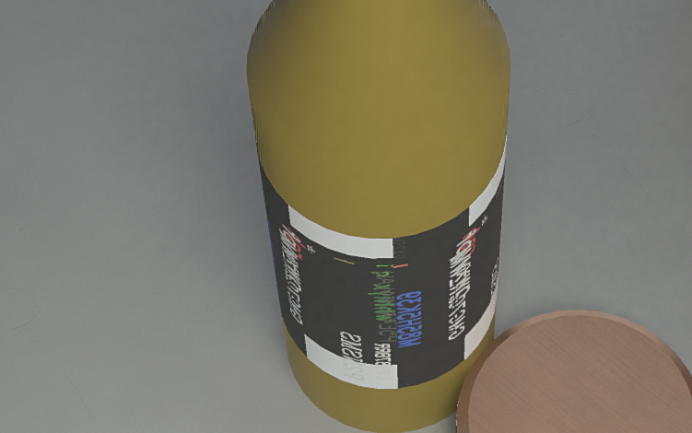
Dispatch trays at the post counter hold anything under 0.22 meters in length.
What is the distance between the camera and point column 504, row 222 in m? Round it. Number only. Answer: 0.79
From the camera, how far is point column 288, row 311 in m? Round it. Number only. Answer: 0.7
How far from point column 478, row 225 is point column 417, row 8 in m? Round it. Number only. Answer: 0.1
